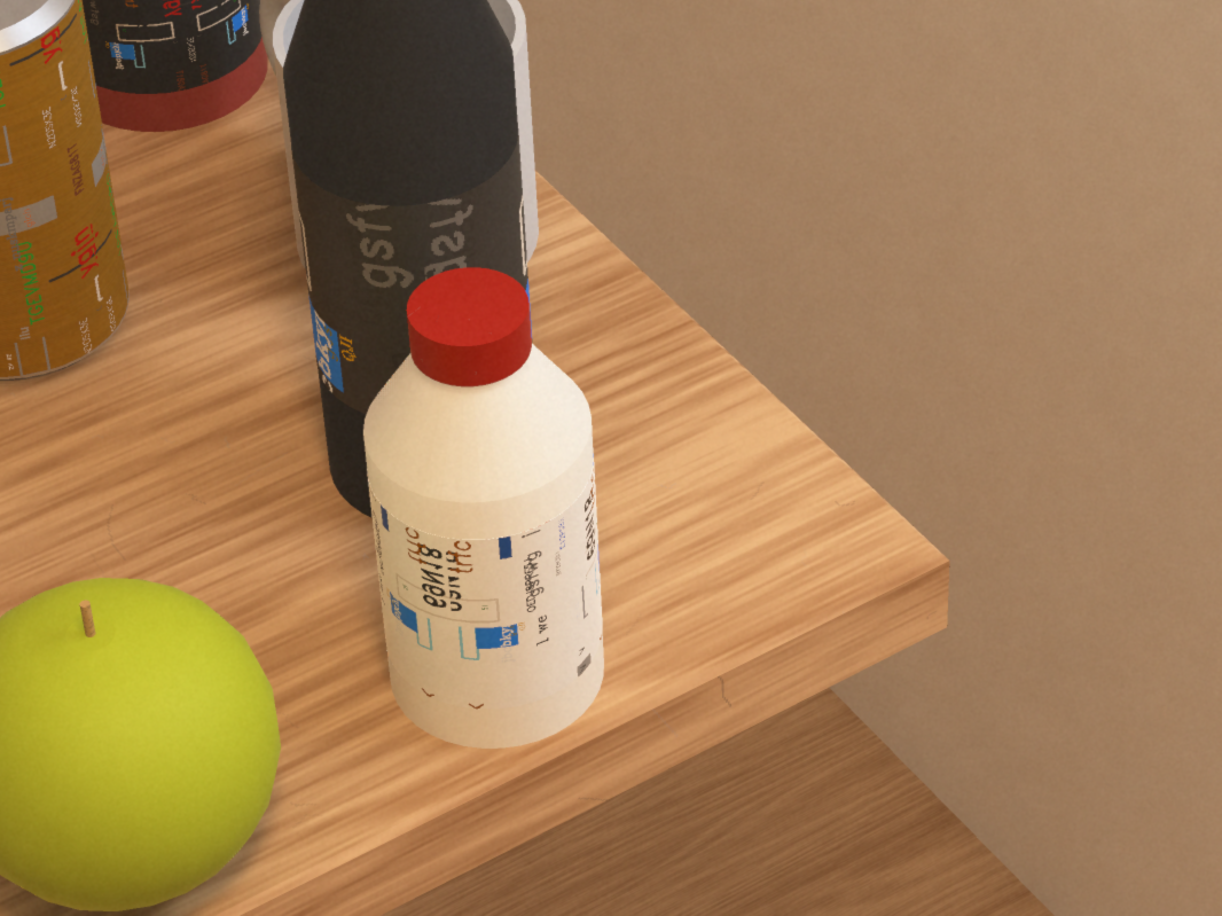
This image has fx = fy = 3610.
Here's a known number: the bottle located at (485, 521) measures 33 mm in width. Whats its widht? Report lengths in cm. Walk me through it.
Real span ~ 3.3 cm (your figure)
Answer: 3.3 cm
